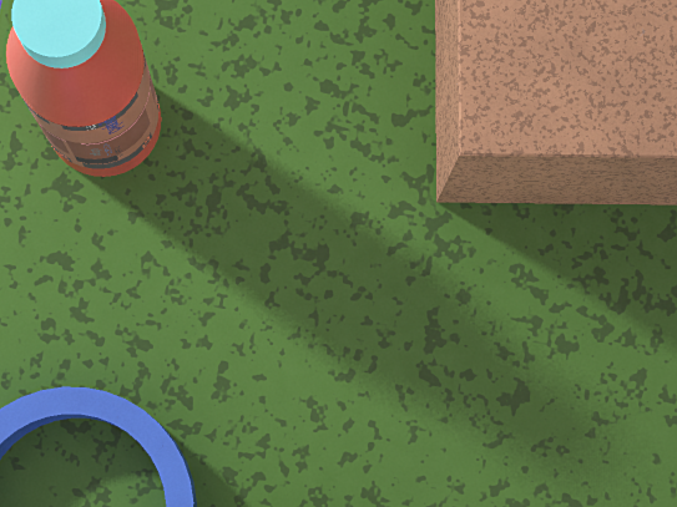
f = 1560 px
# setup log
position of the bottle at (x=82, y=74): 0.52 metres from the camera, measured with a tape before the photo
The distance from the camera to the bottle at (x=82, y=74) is 0.52 metres.
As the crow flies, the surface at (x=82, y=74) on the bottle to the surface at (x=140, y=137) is 0.084 metres.
